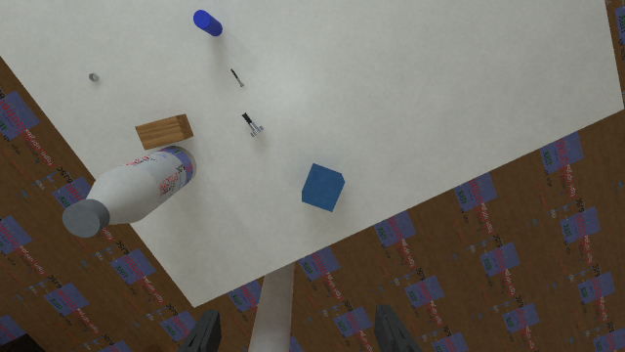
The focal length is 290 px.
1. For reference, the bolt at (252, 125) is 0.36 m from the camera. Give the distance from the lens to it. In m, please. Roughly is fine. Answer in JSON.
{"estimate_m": 0.36}
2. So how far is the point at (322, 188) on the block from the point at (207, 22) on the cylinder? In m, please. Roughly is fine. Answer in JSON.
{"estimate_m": 0.22}
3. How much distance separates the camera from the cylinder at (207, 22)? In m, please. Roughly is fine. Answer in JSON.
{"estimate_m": 0.3}
